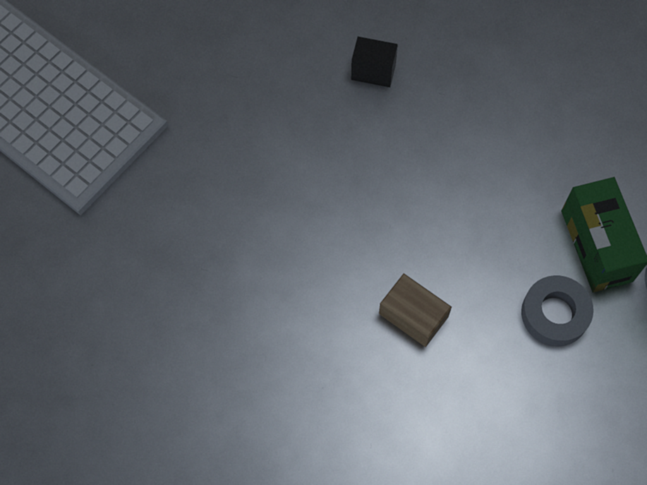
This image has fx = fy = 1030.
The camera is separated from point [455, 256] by 101.1 cm.
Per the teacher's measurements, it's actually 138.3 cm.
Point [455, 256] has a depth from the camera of 138.3 cm.
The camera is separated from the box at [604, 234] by 130.8 cm.
